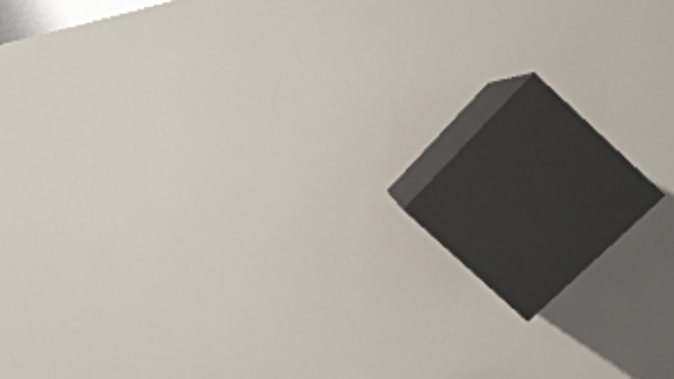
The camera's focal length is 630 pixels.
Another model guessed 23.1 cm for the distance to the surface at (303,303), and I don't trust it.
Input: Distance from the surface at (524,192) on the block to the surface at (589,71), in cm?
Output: My estimate is 5.5 centimetres.
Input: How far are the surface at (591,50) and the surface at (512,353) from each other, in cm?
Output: Estimated: 8.6 centimetres.
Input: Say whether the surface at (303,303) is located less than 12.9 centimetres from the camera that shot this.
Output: no
